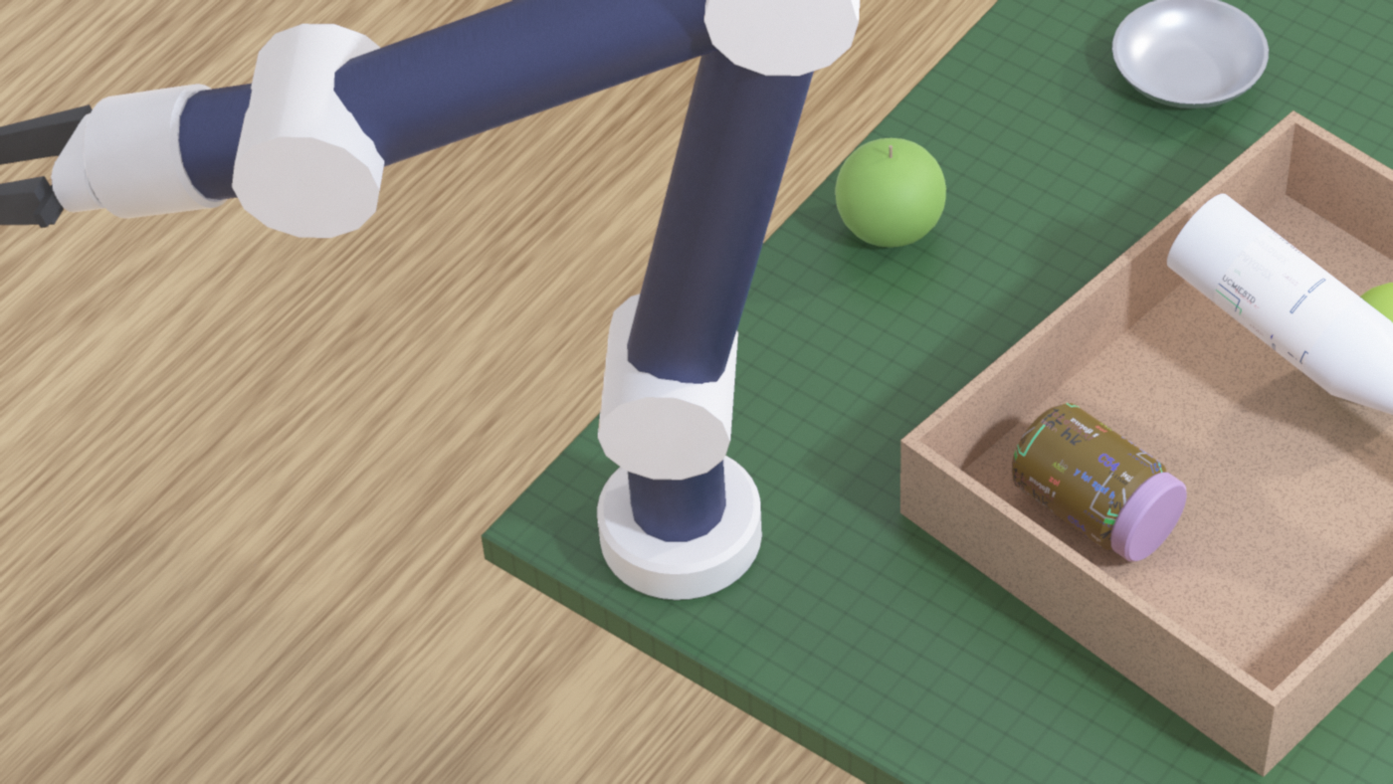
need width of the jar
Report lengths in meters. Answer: 0.07 metres
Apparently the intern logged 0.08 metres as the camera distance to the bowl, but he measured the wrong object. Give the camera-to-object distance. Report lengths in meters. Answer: 2.36 metres
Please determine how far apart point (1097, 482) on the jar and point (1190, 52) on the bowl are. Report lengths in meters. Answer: 0.46 metres
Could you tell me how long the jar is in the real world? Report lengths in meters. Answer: 0.11 metres
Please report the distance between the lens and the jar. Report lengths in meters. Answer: 2.03 metres
